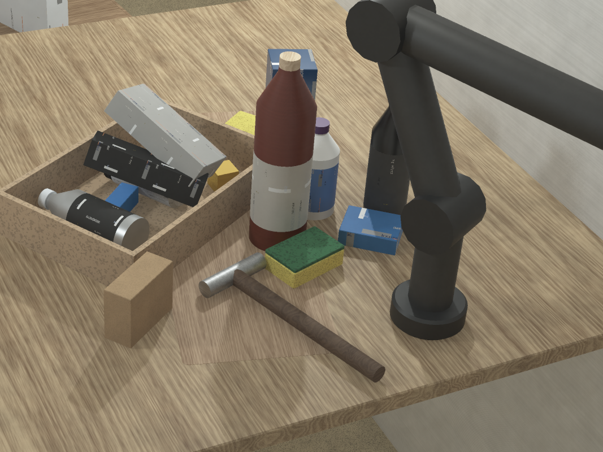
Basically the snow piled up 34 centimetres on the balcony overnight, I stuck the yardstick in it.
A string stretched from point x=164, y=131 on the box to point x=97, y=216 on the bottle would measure 16 centimetres.
